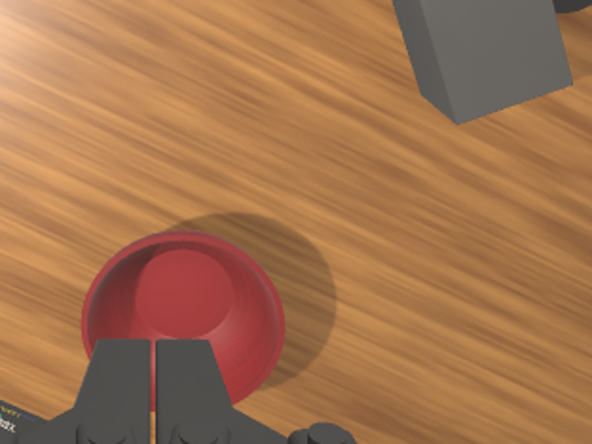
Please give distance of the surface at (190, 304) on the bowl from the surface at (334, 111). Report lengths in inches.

4.9

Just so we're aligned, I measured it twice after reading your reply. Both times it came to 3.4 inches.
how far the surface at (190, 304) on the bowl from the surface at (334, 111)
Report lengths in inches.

3.4

